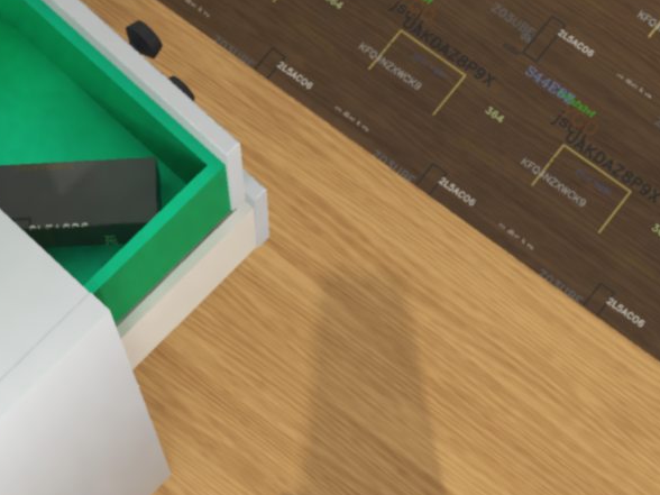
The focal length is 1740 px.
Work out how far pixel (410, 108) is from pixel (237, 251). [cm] 116.6 cm
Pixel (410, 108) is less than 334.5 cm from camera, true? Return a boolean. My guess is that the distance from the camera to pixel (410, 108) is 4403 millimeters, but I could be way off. True
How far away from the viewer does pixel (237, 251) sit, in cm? 127.2 cm
